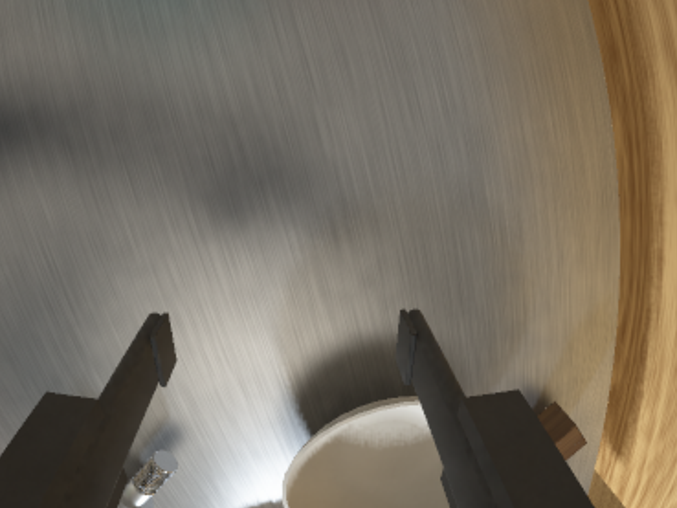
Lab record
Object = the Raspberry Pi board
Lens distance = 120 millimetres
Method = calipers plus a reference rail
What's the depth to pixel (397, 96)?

218 millimetres.

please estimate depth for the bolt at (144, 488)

249 millimetres.

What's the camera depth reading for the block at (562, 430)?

279 millimetres.

